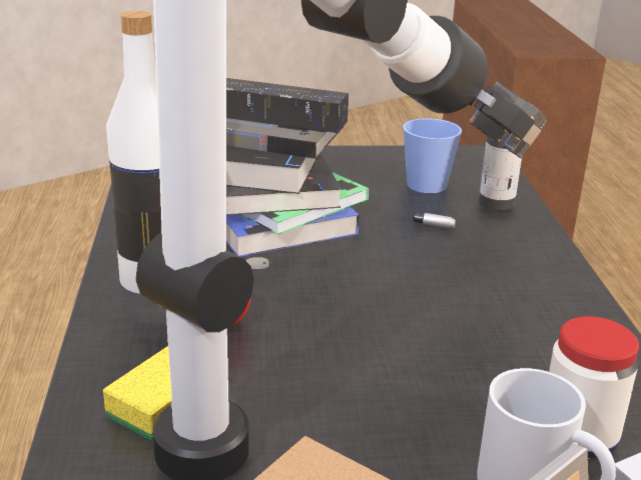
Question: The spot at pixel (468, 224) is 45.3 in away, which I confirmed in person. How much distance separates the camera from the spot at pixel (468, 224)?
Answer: 45.3 in

